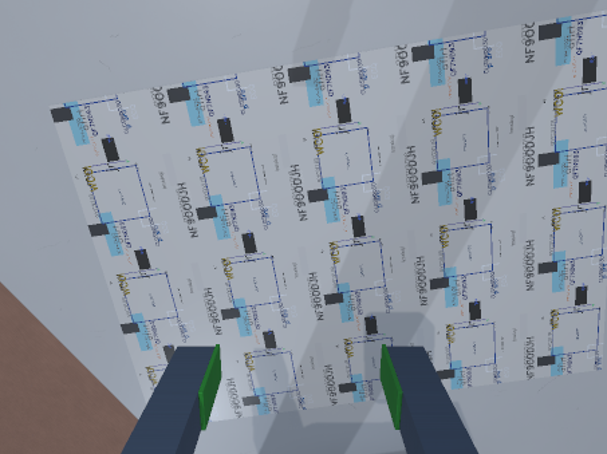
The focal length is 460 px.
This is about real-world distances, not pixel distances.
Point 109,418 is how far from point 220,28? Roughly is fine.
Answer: 1.29 metres
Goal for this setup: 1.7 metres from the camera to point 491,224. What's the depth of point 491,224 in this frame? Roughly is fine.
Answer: 0.26 metres
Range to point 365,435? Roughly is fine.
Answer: 0.3 metres
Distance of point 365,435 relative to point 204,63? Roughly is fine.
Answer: 0.25 metres
